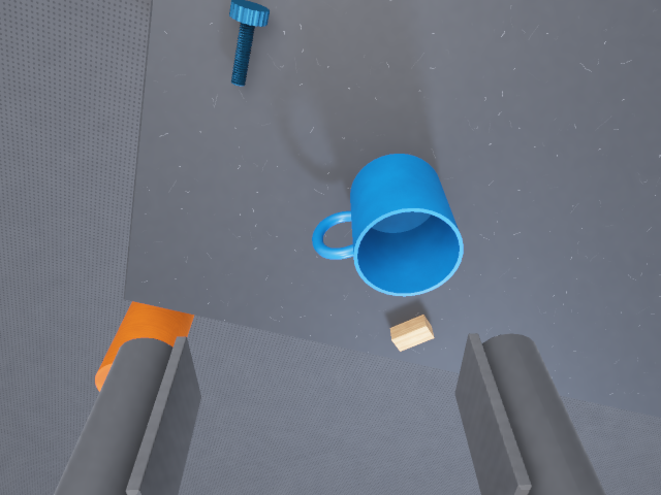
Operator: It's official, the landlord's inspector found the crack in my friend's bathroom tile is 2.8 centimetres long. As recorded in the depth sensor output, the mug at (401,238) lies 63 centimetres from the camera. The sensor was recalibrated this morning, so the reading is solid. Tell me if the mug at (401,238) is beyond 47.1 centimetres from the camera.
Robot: yes
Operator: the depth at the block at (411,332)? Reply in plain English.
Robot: In camera coordinates, the block at (411,332) has a depth of 72 centimetres.
